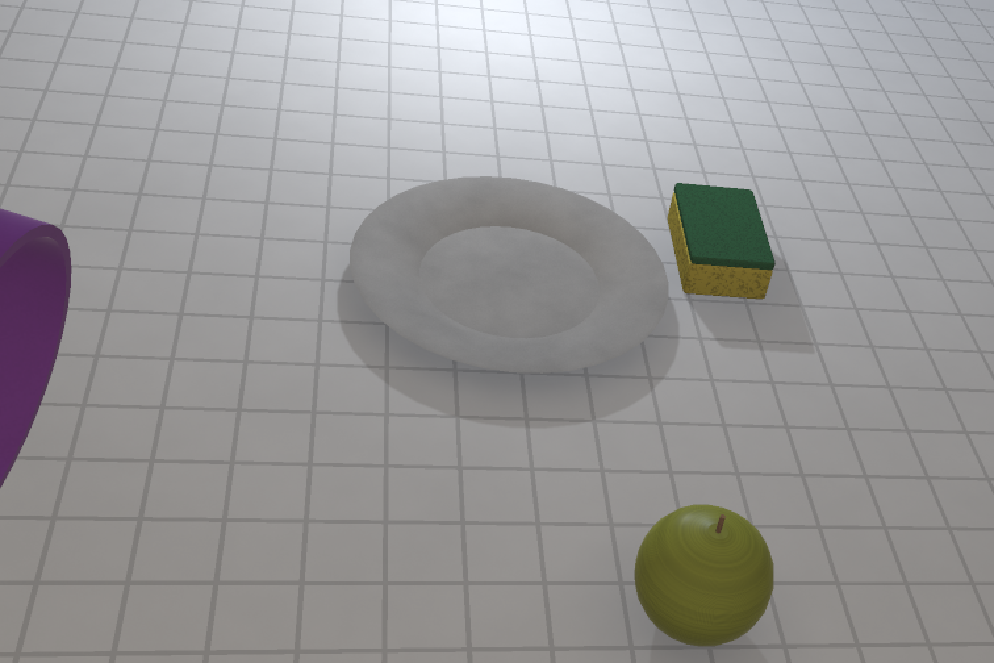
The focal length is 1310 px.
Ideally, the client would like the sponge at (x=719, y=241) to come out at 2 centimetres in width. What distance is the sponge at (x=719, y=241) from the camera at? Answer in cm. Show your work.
Real span: about 6.4 cm
Endpoints: (672, 237), (769, 244)
Apparent span = sqrt((769 - 672)^2 + (244 - 237)^2) = 97 px
Depth = focal length * real span / apparent span = 1310 * 6.4 / 97 = 86.4 cm
